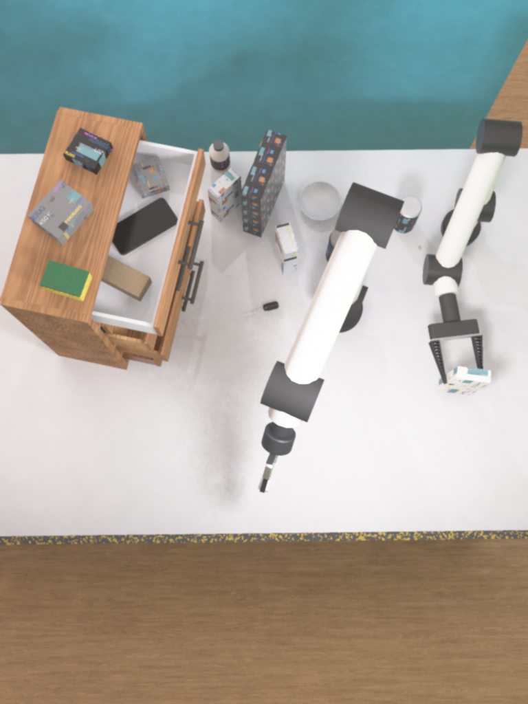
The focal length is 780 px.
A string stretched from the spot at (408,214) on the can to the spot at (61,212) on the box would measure 0.95 metres.
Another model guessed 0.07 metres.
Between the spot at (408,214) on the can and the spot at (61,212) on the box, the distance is 0.95 metres.
